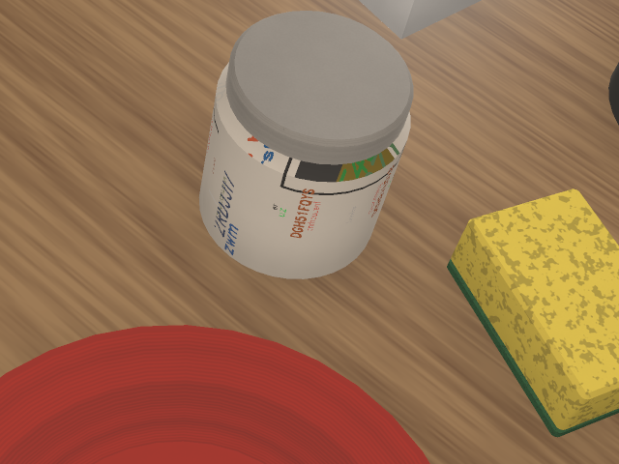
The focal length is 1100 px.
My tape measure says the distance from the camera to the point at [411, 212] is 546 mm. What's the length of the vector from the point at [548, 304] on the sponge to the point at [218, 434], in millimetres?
I get 153 mm.
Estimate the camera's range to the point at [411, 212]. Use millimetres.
Based on your figure, 546 mm.
